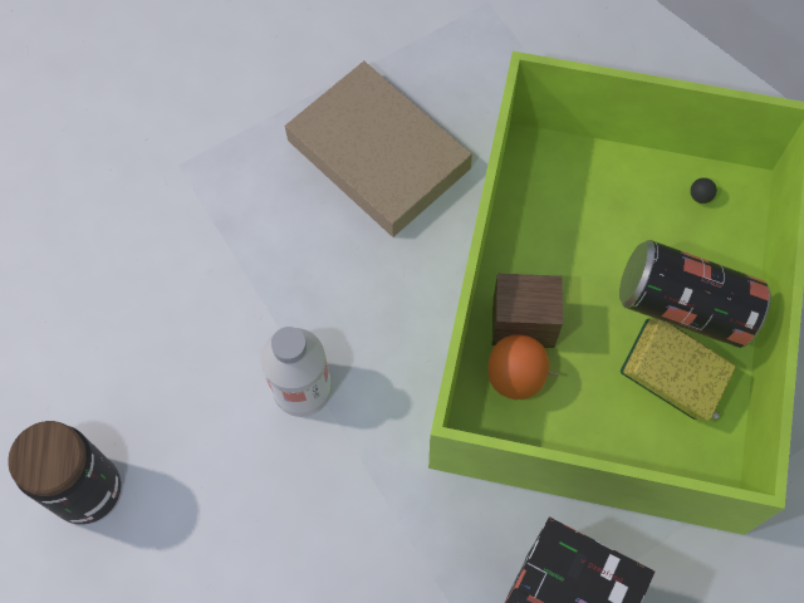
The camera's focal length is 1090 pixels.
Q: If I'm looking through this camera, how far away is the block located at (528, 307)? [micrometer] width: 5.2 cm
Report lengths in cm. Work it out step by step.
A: Actual size = 5.2 cm (given)
Opposite edges: (493, 310), (562, 310)
Apparent size = 562 - 493 = 69 px
Depth = focal length * actual size / apparent size = 1090 * 5.2 / 69 = 82.1 cm
